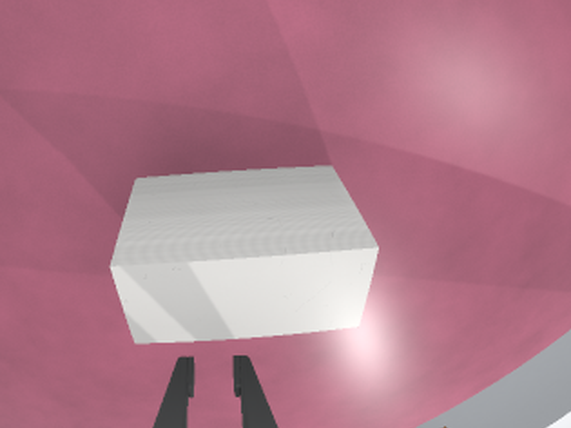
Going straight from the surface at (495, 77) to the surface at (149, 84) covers 133 millimetres.
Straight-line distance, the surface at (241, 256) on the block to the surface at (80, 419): 227 millimetres.
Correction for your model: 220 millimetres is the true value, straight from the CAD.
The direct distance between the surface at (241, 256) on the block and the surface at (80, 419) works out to 220 millimetres.
